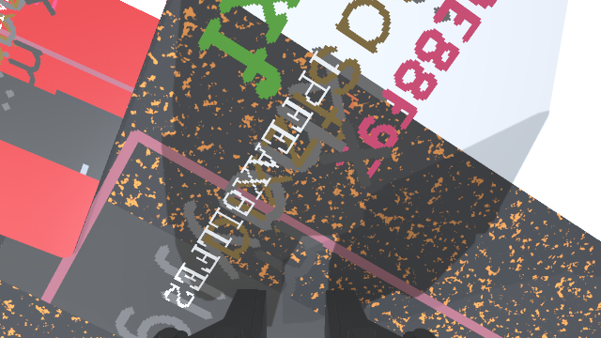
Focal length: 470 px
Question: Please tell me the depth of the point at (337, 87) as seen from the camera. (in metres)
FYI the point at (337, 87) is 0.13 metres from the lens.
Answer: 0.13 metres

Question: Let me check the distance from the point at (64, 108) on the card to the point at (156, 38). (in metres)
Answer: 0.03 metres

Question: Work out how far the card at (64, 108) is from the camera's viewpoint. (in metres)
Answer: 0.13 metres

